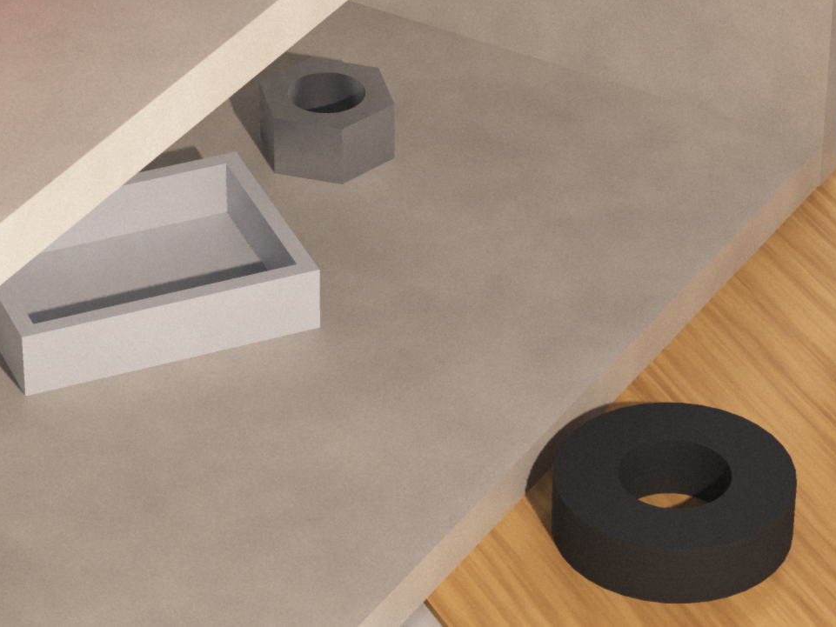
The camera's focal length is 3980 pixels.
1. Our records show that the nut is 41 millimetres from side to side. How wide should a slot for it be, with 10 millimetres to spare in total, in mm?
51
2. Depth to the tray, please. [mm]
1171
